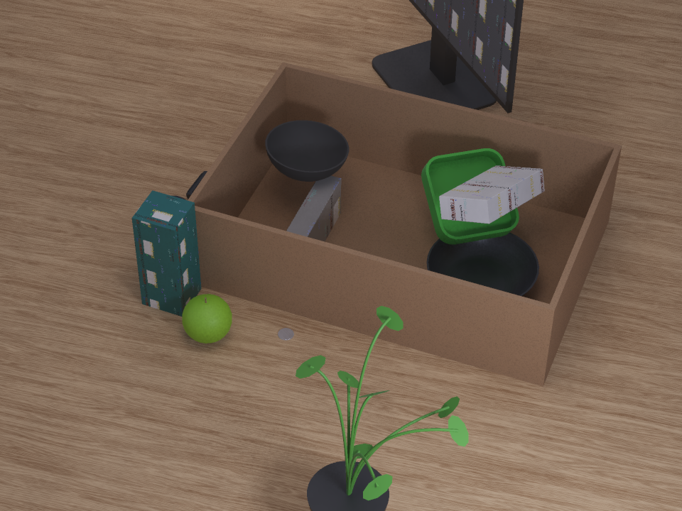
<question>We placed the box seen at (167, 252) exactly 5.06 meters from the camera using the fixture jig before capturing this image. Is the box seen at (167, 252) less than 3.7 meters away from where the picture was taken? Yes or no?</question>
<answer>No.</answer>
